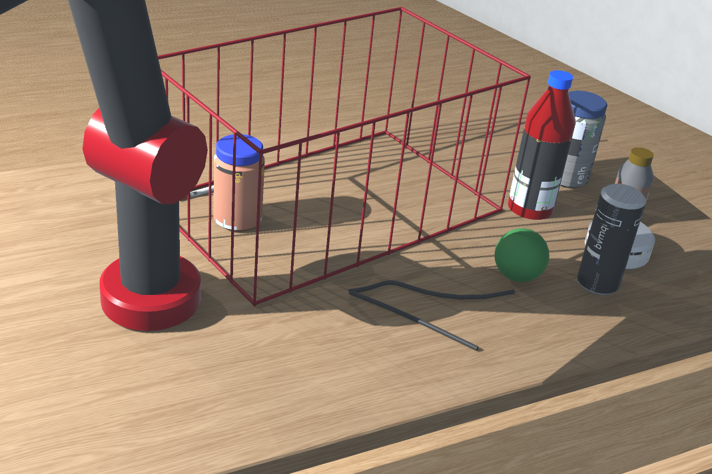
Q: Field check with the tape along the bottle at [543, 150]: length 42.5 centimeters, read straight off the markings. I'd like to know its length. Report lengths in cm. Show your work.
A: Physical size = 42.5 cm, as given
Answer: 42.5 cm
